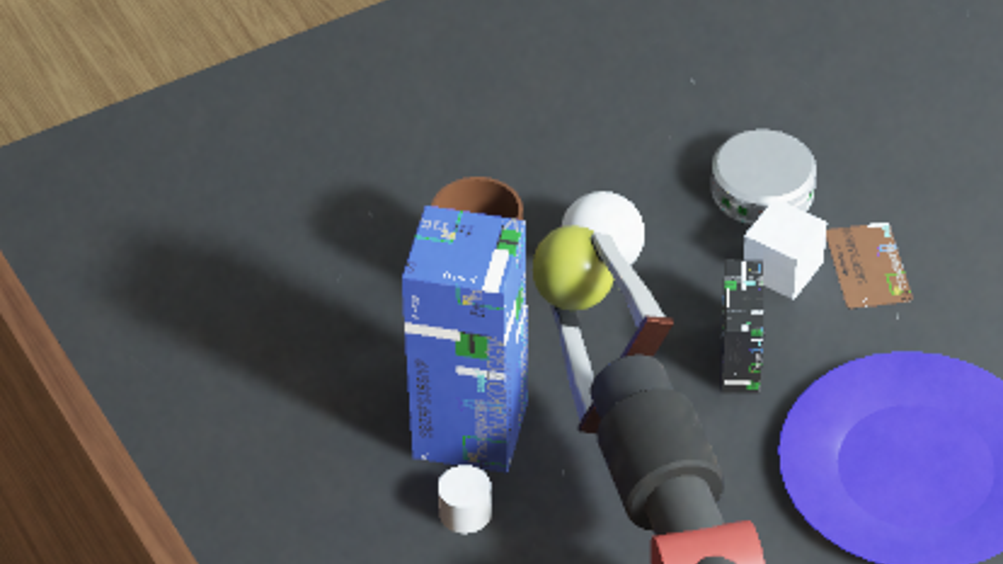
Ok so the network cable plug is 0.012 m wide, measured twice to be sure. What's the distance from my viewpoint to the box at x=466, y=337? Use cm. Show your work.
True size ≈ 8.8 cm
Edge pixels: (406, 340), (525, 337)
Size in the image = √((525 − 406)² + (340 − 337)²) = 119 px
Focal length ≈ 2910 px
Distance = focal length × true size ÷ size in the image = 2910 × 8.8 ÷ 119 = 215.2 cm
